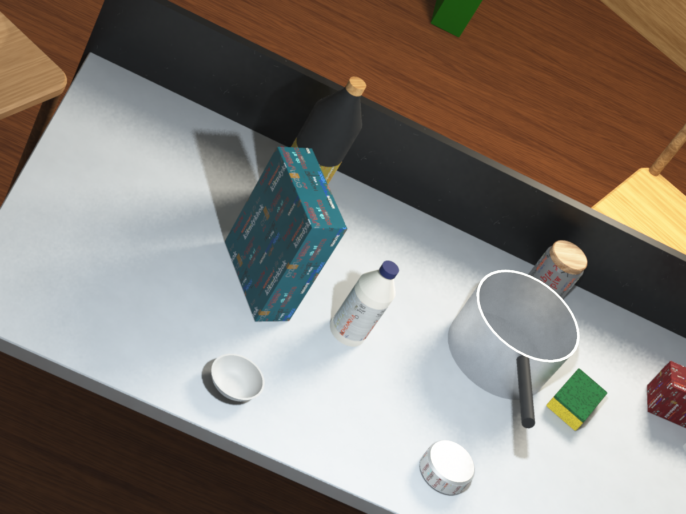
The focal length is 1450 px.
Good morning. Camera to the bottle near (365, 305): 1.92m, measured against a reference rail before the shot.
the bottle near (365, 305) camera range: 1.92m
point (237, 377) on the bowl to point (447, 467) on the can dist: 0.29m
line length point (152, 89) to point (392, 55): 1.43m
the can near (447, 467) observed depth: 1.86m
